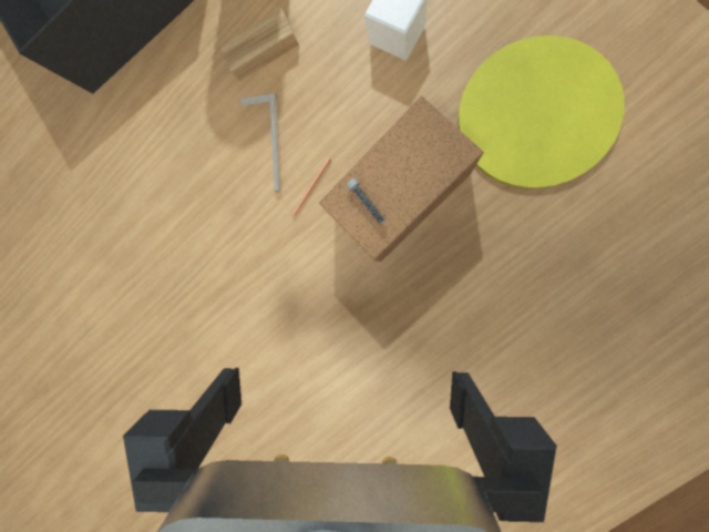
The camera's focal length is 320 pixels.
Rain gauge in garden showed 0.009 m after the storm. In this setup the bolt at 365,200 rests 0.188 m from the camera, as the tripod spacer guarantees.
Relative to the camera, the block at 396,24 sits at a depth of 0.206 m.
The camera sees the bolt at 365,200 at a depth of 0.188 m.
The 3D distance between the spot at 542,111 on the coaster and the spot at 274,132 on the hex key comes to 0.193 m.
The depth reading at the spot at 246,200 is 0.257 m.
